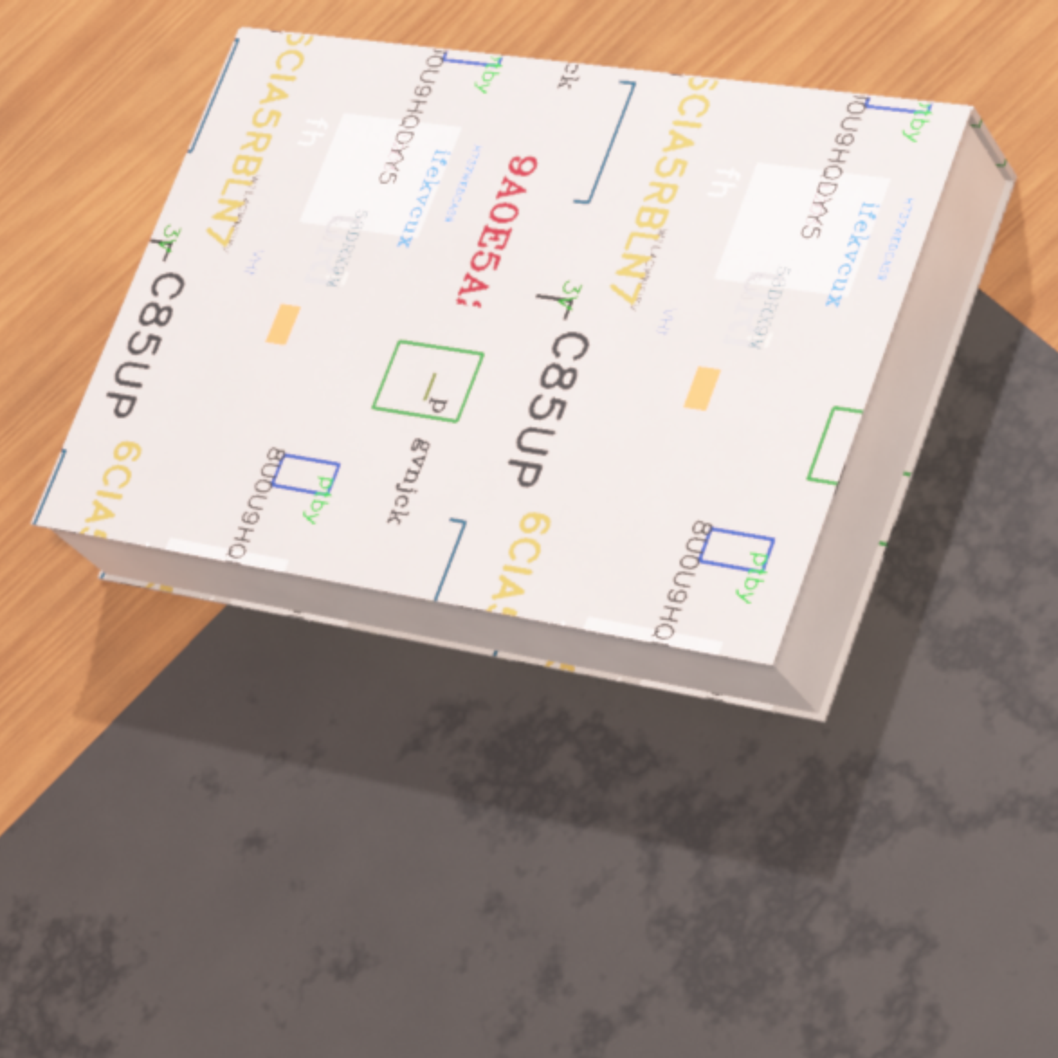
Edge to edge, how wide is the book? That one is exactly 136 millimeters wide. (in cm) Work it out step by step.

Physical size = 13.6 cm (as stated)
No estimate is needed, so the answer is 13.6 cm.
